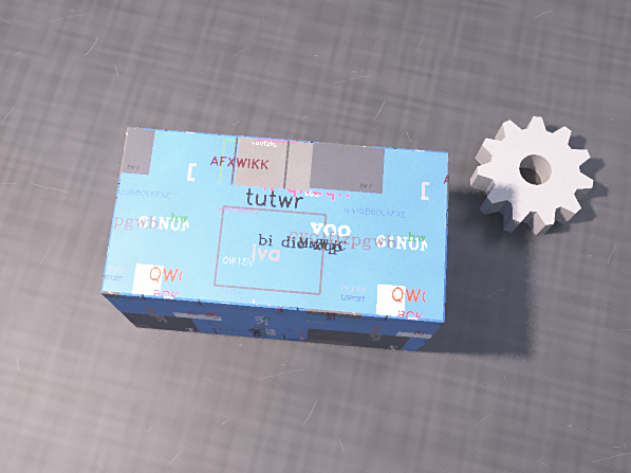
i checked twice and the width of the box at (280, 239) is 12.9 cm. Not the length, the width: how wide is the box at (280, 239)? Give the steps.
True span = 12.9 cm (your figure)
No estimate is needed, so the answer is 12.9 cm.
